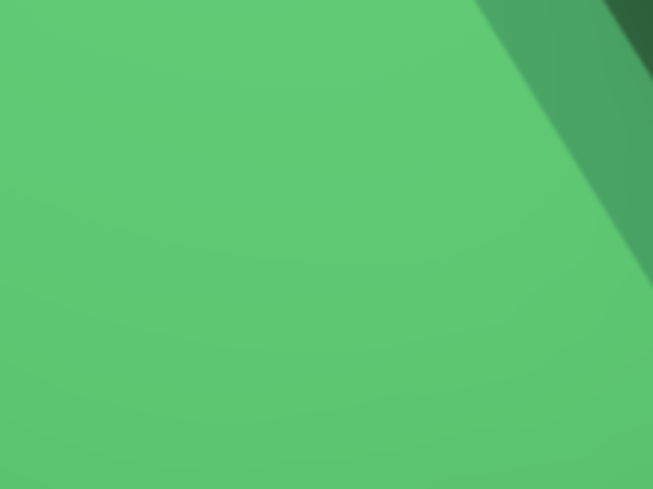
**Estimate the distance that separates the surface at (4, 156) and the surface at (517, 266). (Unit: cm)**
6.2 cm.

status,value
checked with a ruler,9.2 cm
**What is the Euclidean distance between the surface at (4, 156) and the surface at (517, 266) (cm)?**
9.2 cm.

